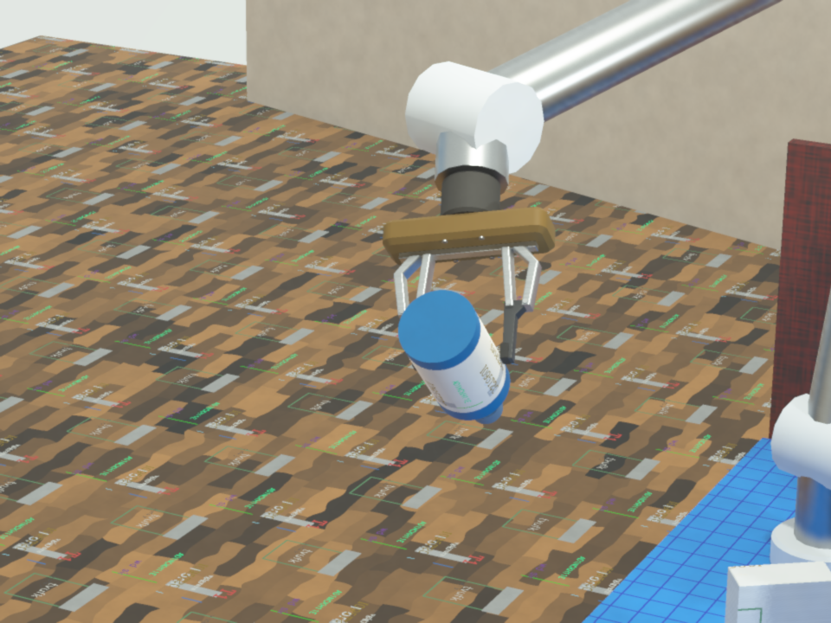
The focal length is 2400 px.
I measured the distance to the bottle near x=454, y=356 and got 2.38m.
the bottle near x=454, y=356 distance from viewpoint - 2.38m
